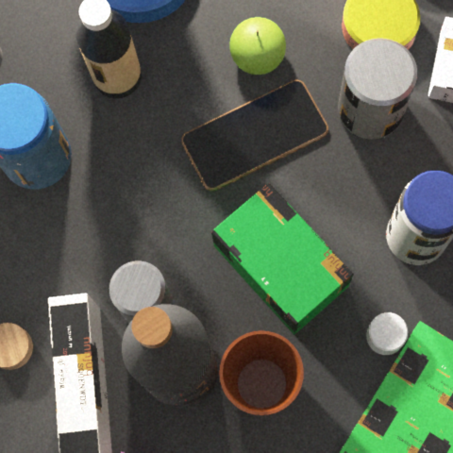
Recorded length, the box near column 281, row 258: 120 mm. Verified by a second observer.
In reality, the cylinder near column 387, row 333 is 39 mm wide.
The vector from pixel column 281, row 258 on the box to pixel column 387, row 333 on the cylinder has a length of 121 mm.
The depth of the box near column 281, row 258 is 953 mm.
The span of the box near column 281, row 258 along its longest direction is 120 mm.
